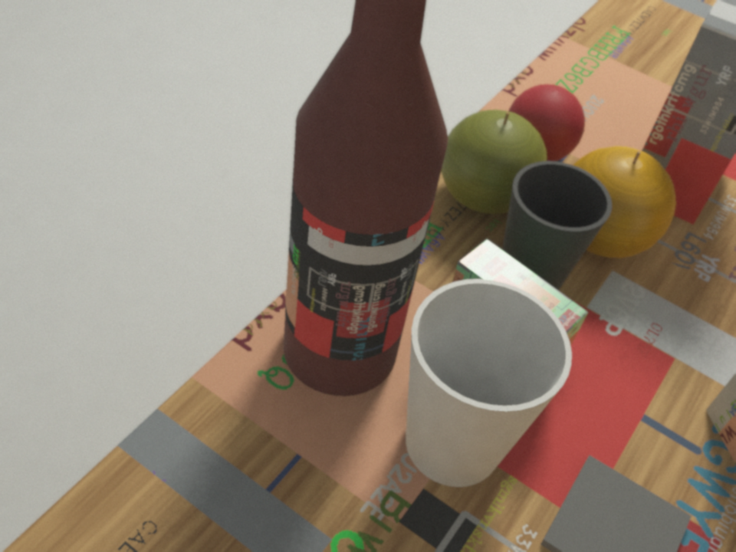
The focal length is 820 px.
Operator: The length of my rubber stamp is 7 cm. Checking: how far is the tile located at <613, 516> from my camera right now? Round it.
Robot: About 48 cm.
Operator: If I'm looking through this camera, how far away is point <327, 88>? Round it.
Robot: About 37 cm.
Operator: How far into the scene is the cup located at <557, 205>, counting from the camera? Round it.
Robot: About 58 cm.
